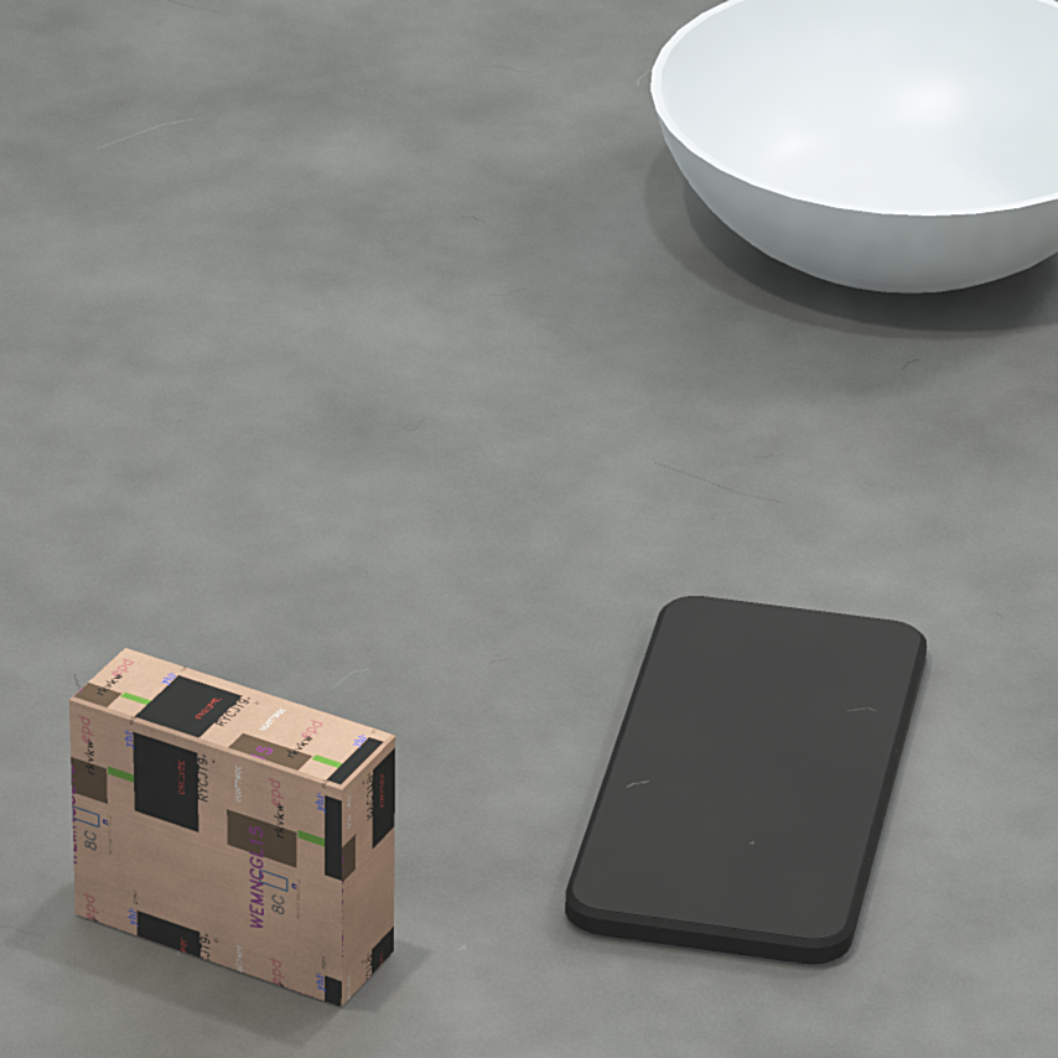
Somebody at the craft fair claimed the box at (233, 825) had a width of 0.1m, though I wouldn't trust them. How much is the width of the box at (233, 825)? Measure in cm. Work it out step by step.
Distance ≈ 151.2 cm
Edges: (72, 775), (393, 879)
Span in the image = √((393 − 72)² + (879 − 775)²) = 337 px
Focal length ≈ 5740 px
Real span = distance × span in the image ÷ focal length = 151.2 × 337 ÷ 5740 = 8.9 cm
